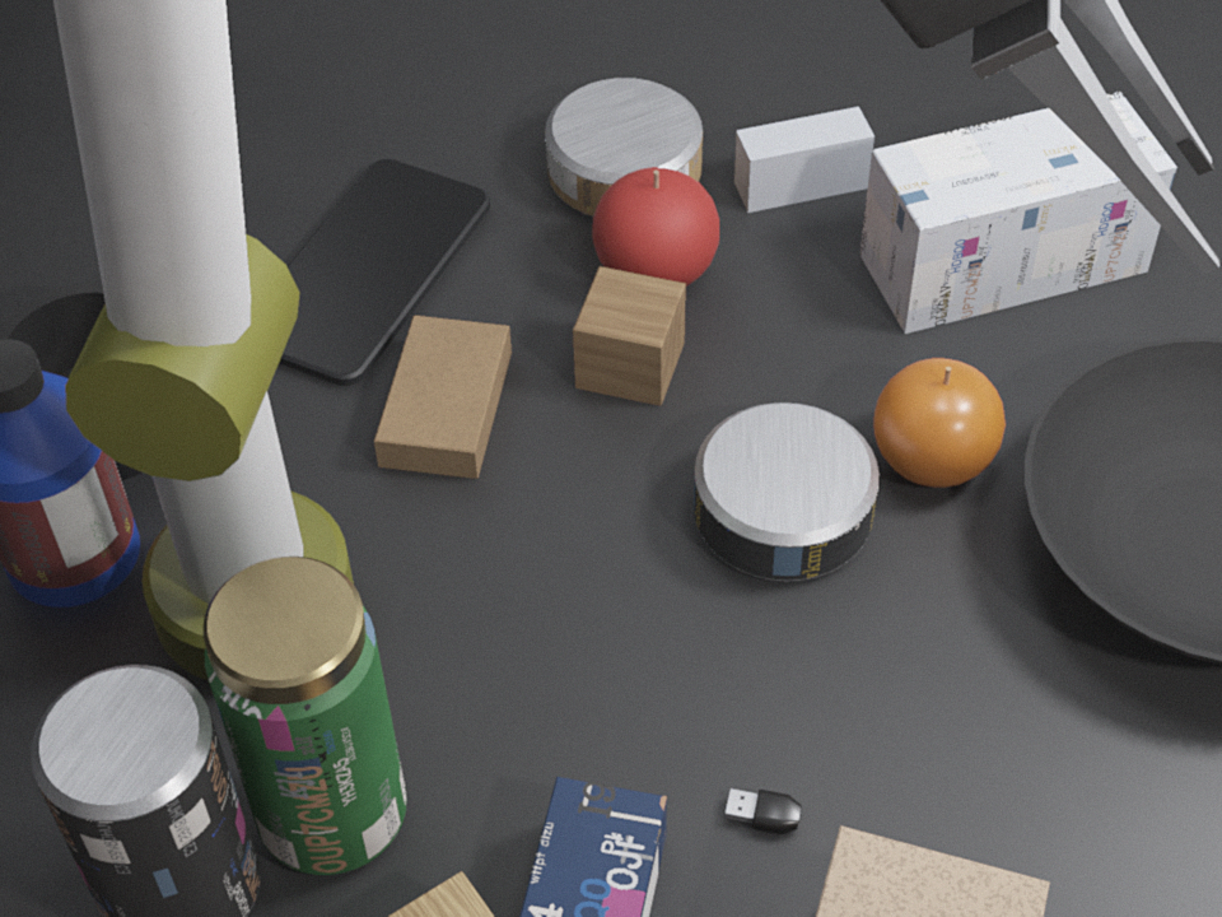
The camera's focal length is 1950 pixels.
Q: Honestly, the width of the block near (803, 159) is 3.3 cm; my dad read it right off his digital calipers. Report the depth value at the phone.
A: ~77.5 cm
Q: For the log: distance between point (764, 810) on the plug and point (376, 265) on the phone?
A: ~28.3 cm
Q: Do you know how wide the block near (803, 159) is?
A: 3.3 cm
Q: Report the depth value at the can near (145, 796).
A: ~52.8 cm
